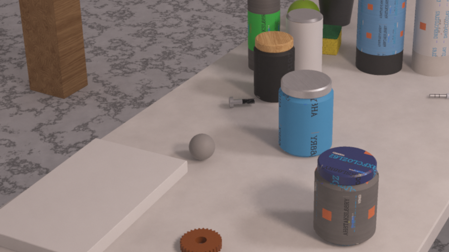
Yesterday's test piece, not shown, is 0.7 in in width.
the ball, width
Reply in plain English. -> Maybe 1.5 in.
